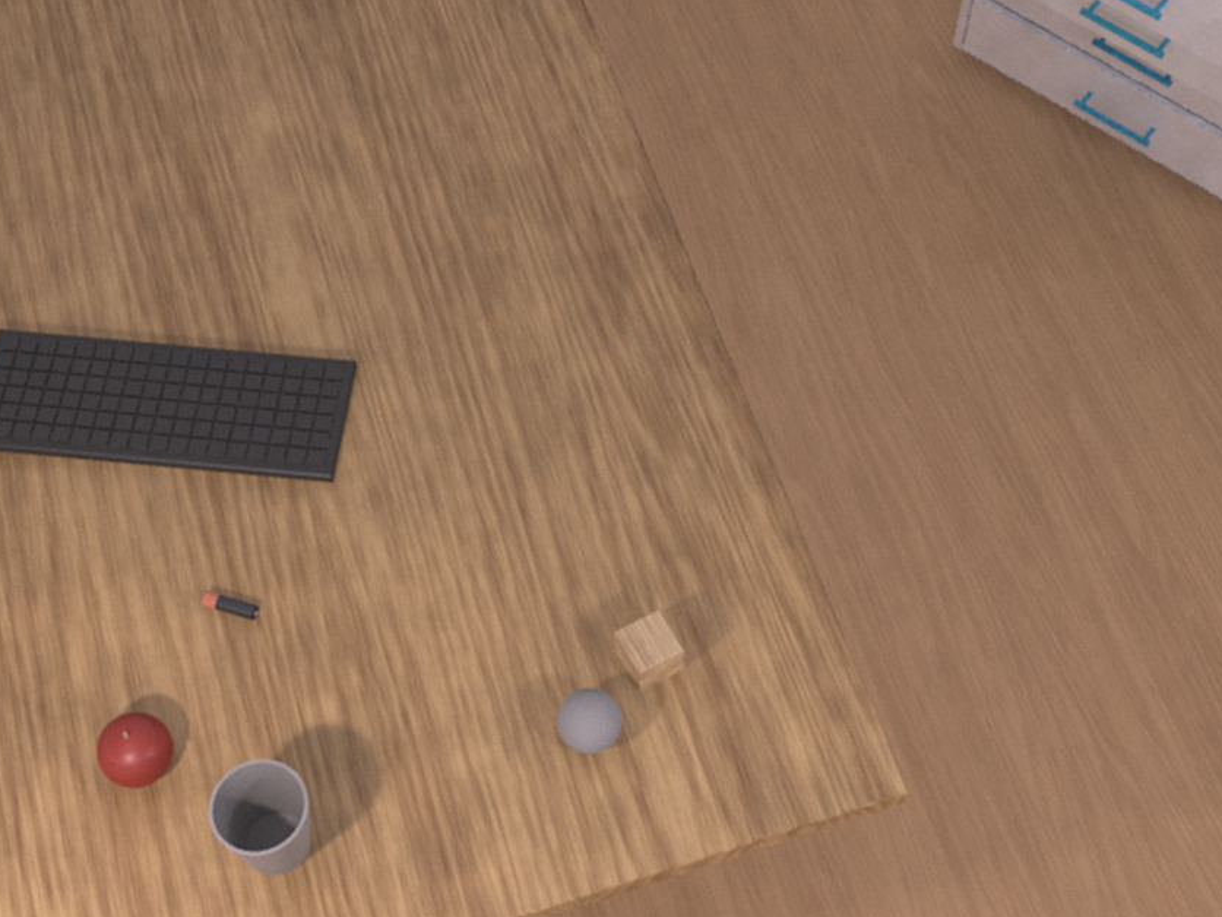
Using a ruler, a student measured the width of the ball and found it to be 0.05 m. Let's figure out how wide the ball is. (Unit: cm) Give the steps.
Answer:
Physical size ≈ 5.0 cm (from the question)
No estimate is needed, so the answer is 5.0 cm.
